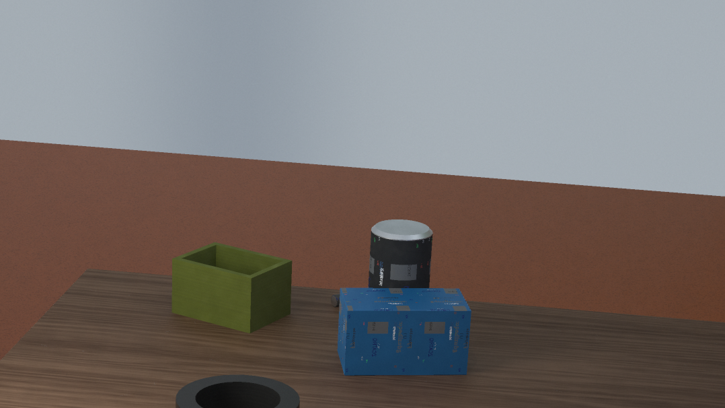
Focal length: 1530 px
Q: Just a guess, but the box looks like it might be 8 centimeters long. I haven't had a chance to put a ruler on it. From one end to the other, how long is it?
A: I'd say 13 centimeters.
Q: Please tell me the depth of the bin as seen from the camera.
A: Maybe 165 centimeters.
